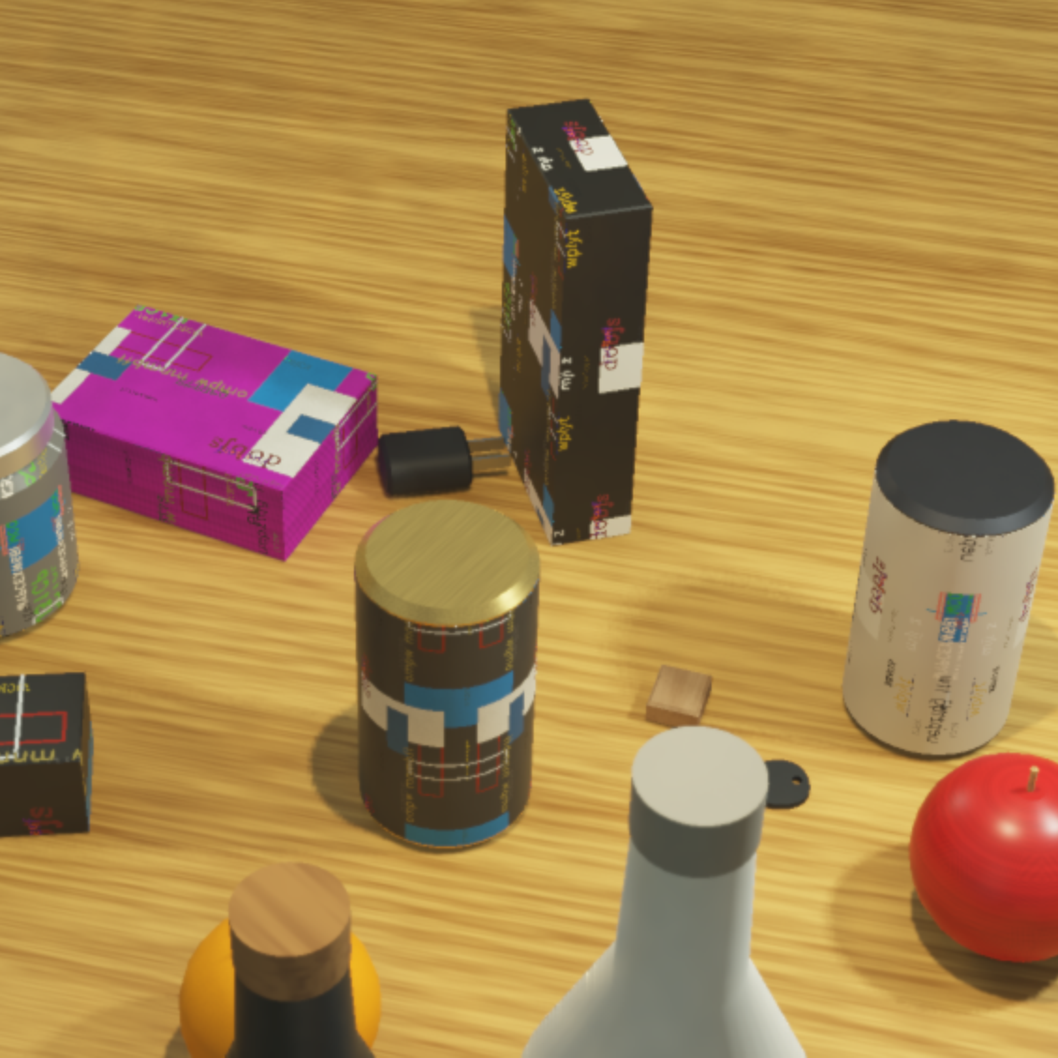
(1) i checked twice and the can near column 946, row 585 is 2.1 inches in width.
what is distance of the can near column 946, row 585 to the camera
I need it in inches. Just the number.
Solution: 29.9
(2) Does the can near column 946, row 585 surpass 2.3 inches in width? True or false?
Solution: false
